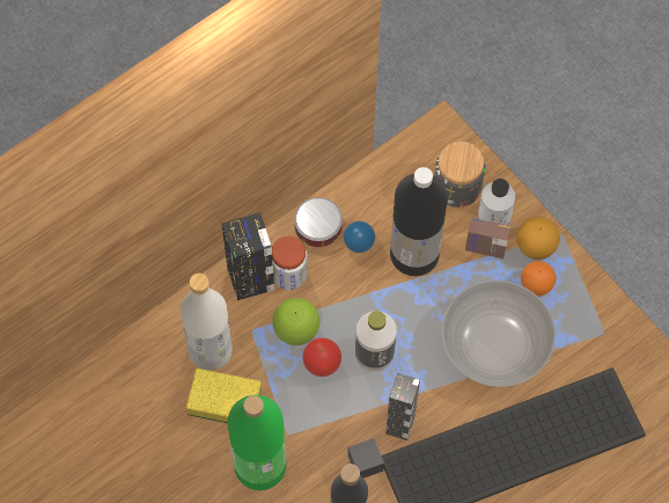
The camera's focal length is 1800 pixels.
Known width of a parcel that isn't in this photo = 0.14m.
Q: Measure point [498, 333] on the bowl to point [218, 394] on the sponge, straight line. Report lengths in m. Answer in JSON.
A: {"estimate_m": 0.5}
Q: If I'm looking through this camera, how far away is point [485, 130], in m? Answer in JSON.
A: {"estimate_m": 4.09}
